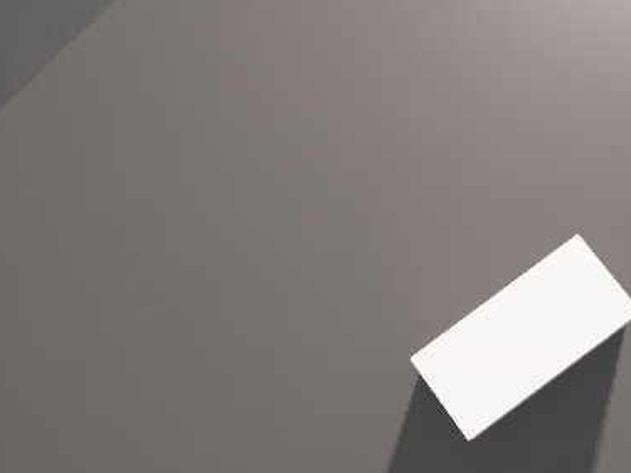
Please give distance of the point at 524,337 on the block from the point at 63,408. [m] 0.257m
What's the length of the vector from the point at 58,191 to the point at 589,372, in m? 0.317m
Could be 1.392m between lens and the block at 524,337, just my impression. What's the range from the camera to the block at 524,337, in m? 0.38m
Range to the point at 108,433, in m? 0.47m
